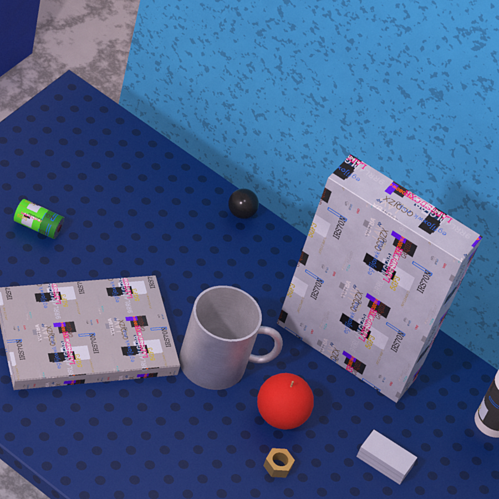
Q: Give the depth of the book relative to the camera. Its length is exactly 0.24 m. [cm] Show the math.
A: Actual size ≈ 24.0 cm, as given
Opposite edges: (3, 339), (168, 323)
Size in pixels = √((168 − 3)² + (339 − 323)²) = 166 px
Focal length ≈ 1830 px
Distance from the camera = focal length × actual size ÷ size in pixels = 1830 × 24.0 ÷ 166 = 264.6 cm
